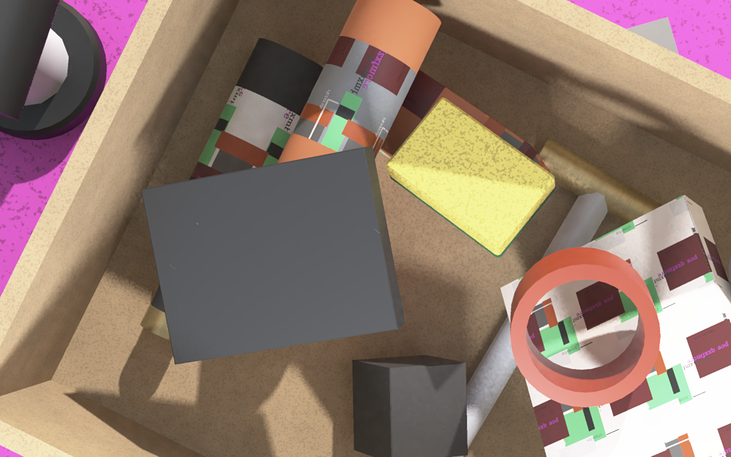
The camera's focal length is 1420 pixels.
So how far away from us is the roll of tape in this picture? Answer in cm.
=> 94 cm
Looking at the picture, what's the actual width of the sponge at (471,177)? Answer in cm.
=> 7 cm
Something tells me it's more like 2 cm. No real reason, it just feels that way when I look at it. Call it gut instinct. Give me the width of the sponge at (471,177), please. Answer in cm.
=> 7 cm
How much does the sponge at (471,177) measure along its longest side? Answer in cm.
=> 10 cm
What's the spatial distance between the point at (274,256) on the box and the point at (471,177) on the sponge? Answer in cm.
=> 14 cm
